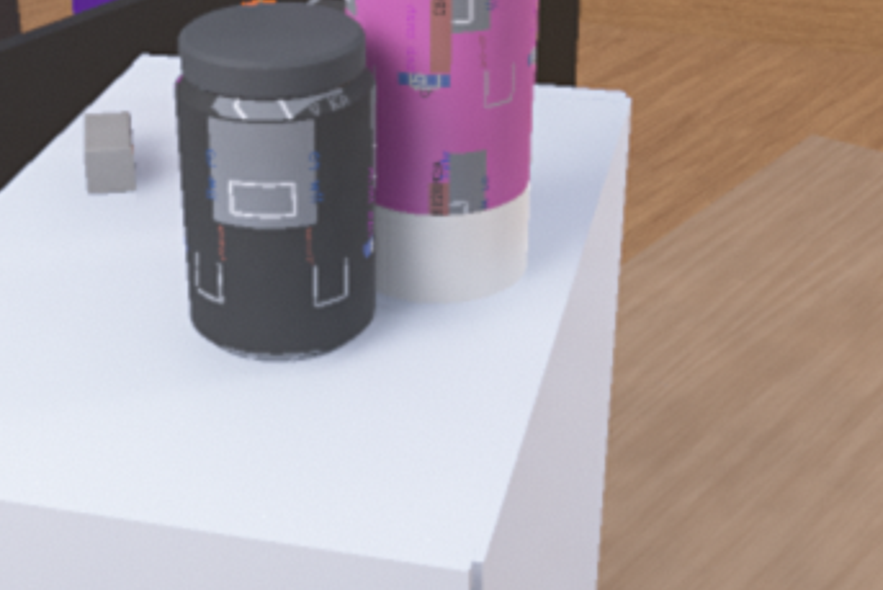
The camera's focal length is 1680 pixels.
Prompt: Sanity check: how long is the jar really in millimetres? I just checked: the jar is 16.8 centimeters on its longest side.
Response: The true length of the jar, not its pixel size, is 168 mm.

